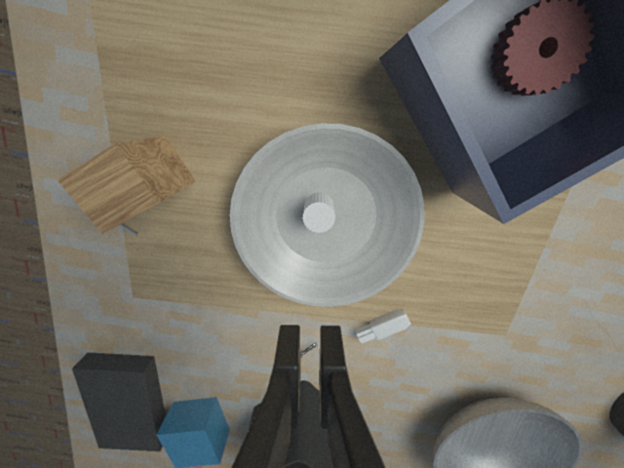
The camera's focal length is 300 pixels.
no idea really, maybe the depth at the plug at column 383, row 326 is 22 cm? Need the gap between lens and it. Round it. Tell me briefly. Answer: I'd estimate 27 cm.
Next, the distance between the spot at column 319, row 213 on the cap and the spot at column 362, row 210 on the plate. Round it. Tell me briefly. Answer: The distance is about 4 cm.
